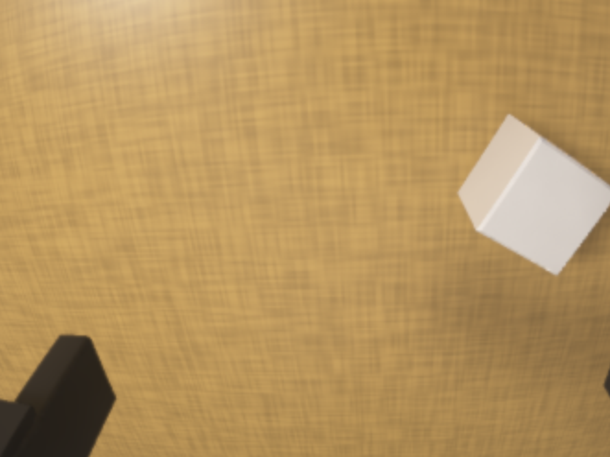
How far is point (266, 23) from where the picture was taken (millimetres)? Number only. 181
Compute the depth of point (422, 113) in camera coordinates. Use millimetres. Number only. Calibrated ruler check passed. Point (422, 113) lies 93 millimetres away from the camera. 93
